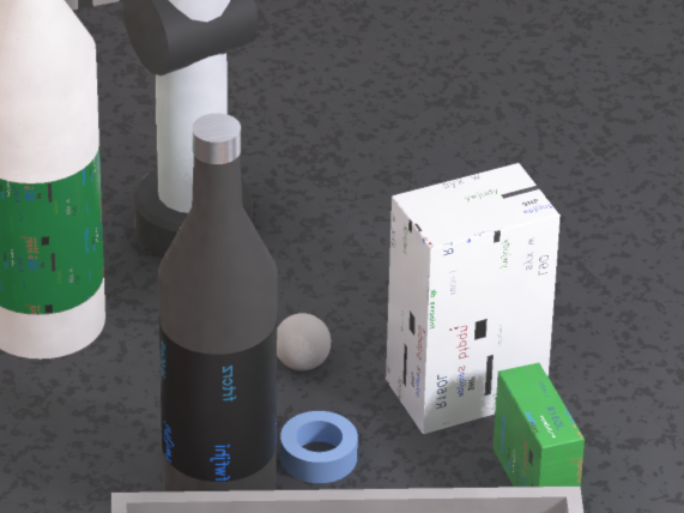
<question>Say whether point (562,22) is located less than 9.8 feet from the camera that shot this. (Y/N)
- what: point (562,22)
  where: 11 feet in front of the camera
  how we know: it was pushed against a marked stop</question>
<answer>N</answer>
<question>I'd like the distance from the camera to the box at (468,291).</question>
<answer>9.2 feet.</answer>
